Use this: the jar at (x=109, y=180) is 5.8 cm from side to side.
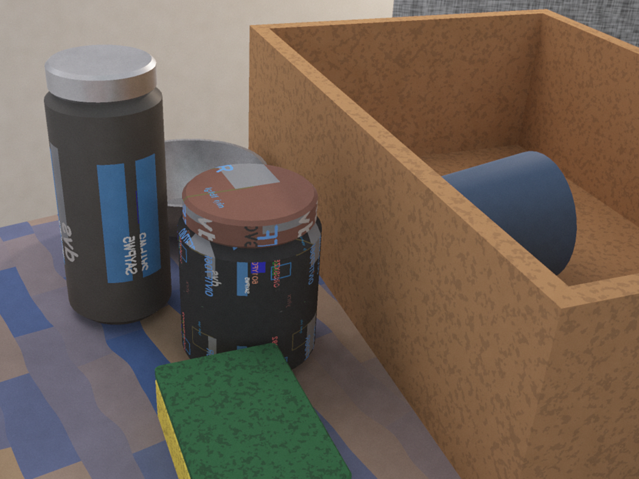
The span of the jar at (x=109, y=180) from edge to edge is 5.8 cm.
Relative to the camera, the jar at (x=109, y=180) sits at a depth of 41 cm.
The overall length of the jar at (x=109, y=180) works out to 15.4 cm.
